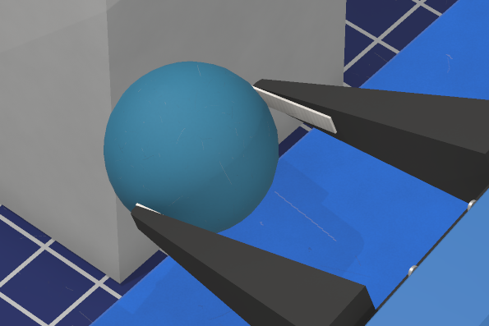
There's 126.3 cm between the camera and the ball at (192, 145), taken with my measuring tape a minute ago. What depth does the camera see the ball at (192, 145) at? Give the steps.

Distance from the camera ≈ 126.3 cm (given)
No estimate is needed, so the answer is 126.3 cm.
